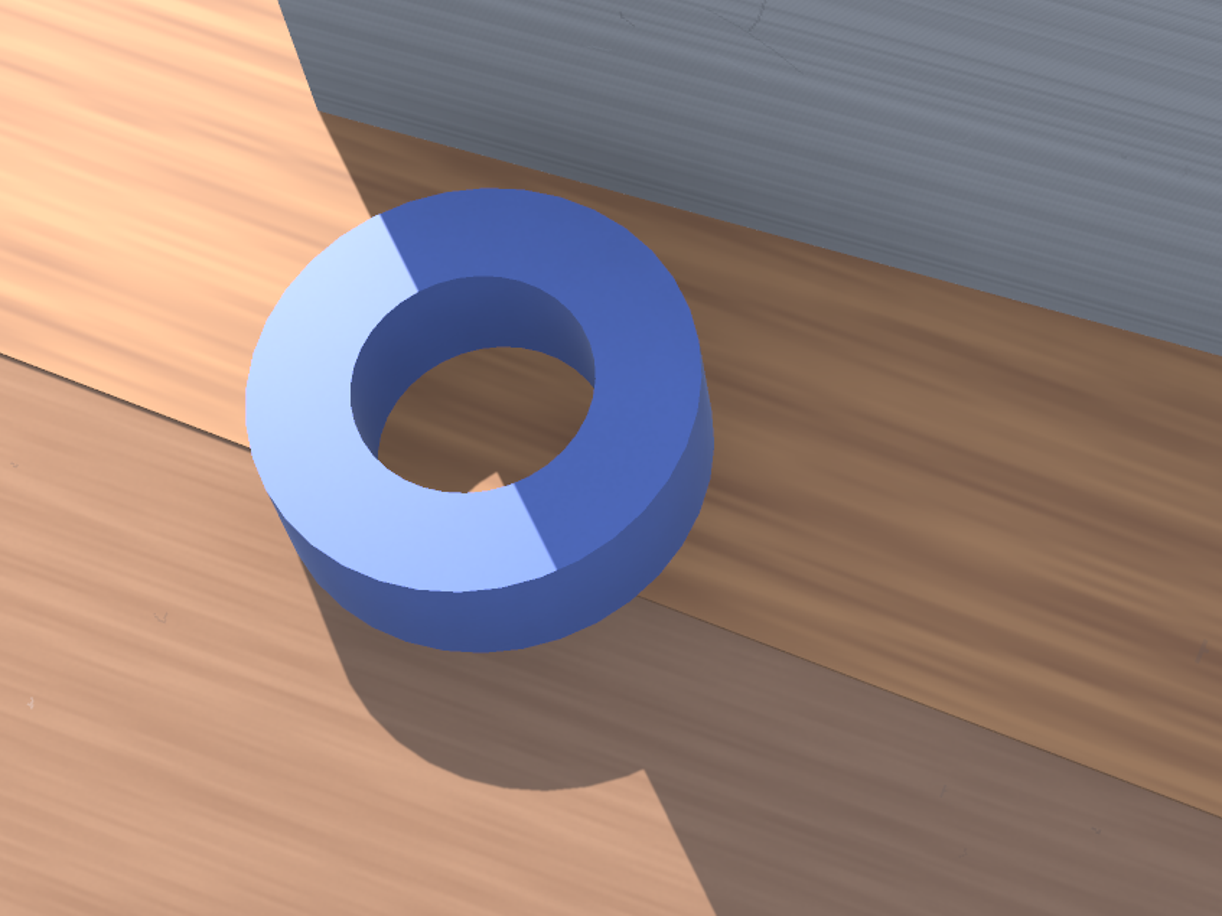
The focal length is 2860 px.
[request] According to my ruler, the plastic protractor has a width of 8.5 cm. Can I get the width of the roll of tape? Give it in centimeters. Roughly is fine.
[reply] approximately 6 cm
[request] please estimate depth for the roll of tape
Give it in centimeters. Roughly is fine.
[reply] approximately 38 cm
